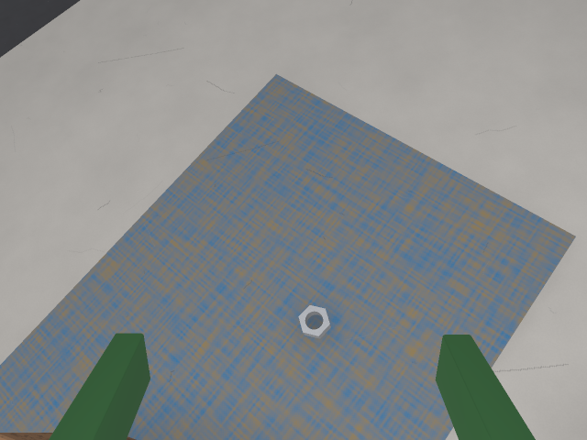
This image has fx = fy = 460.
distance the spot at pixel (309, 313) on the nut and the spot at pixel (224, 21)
approx. 263 mm
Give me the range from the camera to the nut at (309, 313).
approx. 264 mm
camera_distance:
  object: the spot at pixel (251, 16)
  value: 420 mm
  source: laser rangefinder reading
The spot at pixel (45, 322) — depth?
approx. 323 mm
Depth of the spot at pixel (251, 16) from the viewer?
420 mm
